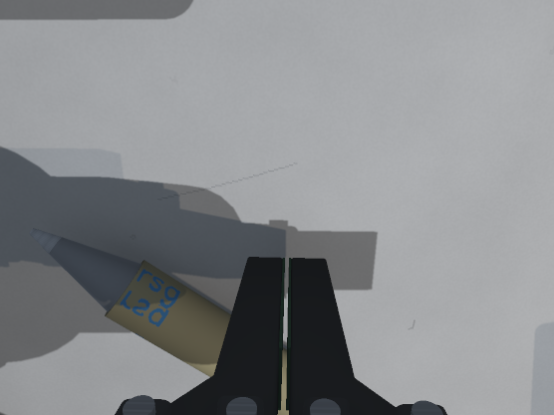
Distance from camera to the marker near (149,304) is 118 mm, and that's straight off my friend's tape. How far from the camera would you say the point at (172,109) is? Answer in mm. 116 mm.
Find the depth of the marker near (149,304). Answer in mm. 118 mm.
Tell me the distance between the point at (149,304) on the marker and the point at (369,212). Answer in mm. 64 mm.
